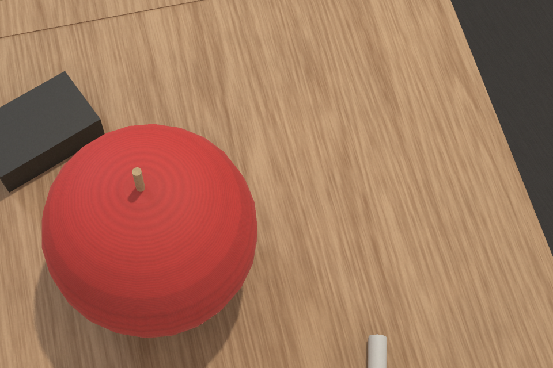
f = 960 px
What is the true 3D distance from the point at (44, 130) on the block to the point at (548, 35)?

194.4 centimeters

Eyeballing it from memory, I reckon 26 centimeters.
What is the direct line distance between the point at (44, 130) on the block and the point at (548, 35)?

194.4 centimeters

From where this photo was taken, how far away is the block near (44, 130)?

32.8 centimeters

